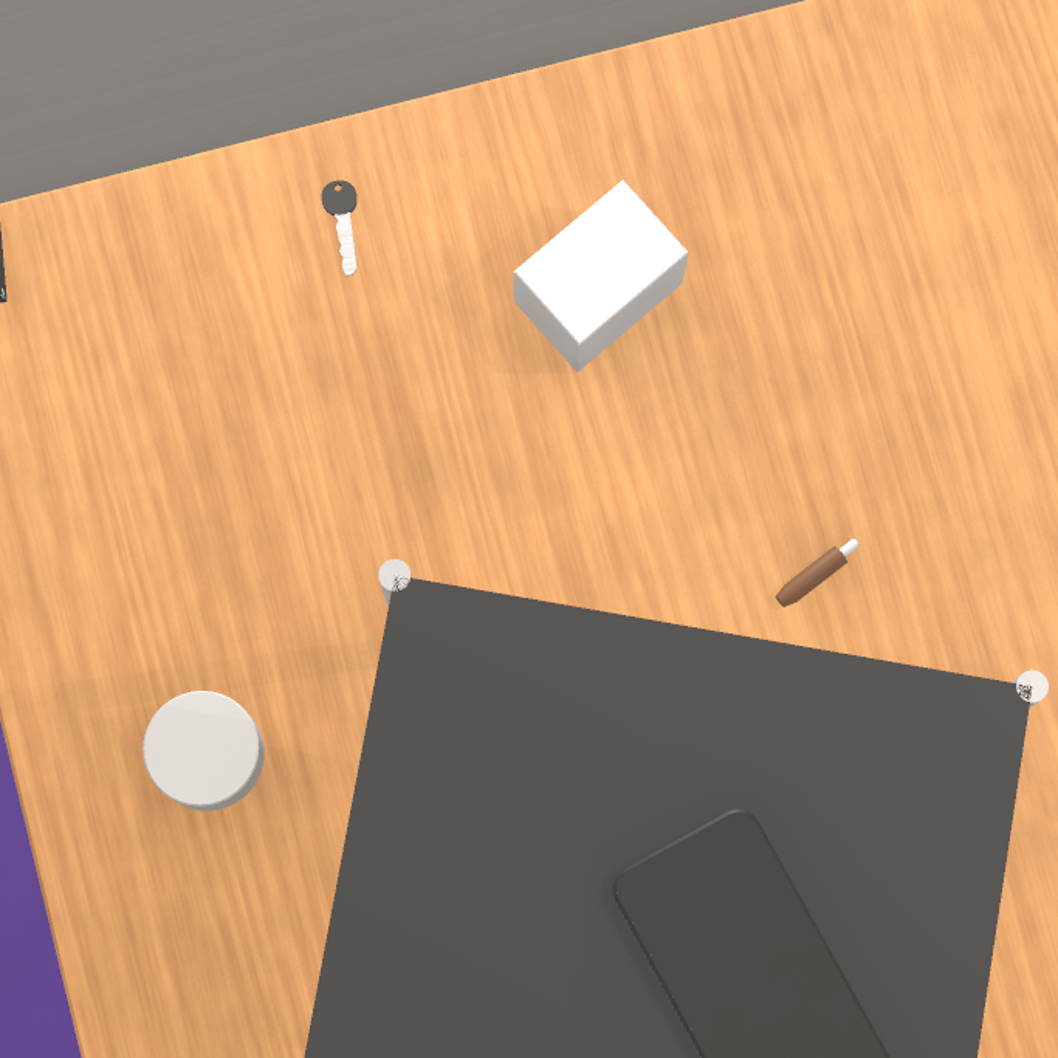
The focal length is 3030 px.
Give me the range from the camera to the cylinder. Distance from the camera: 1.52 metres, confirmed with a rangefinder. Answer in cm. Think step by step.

Distance ≈ 152.0 cm, as given
Answer: 152.0 cm
